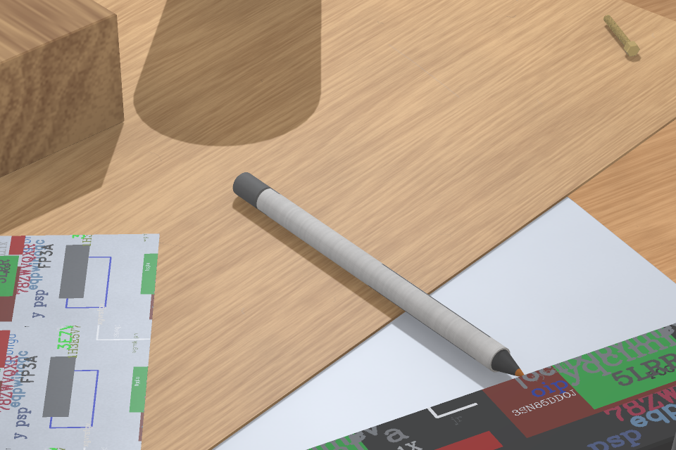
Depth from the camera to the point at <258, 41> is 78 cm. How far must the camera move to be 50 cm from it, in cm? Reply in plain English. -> That would be 28 cm.
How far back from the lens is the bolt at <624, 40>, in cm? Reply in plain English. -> The range from the camera to the bolt at <624, 40> is 77.2 cm.
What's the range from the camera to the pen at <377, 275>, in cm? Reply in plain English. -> Measured from the camera, the pen at <377, 275> is 67 cm away.
